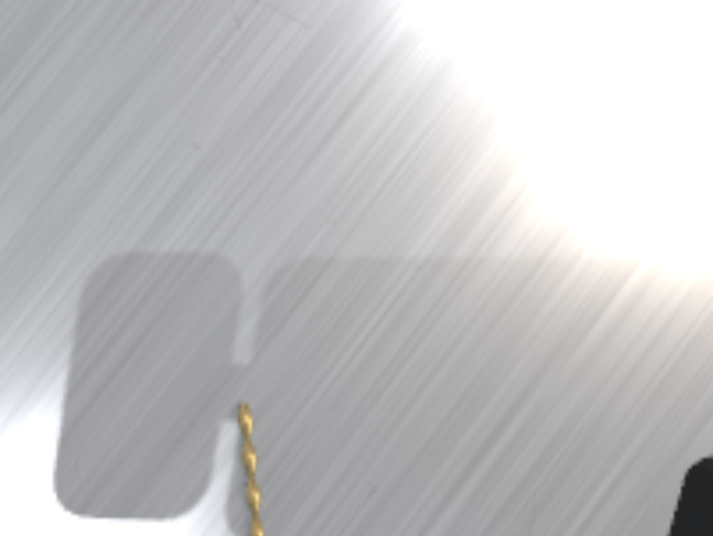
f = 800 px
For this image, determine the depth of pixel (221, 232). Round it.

Approximately 18 cm.

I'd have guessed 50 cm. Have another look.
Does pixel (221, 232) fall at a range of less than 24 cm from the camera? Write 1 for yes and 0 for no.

1

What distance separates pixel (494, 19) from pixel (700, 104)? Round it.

Approximately 5 cm.

